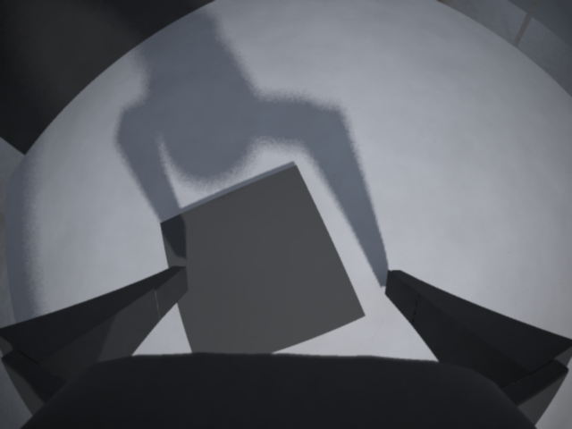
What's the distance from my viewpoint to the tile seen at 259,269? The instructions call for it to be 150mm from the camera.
136mm

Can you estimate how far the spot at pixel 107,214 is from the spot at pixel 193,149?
88mm

